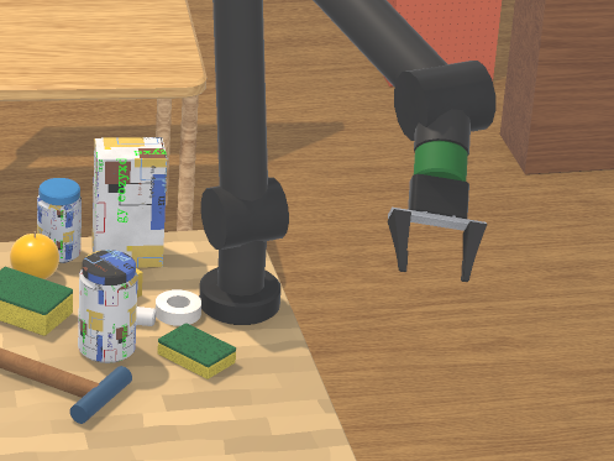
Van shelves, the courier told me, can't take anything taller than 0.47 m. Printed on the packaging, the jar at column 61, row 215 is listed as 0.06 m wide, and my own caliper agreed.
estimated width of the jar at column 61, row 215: 0.06 m
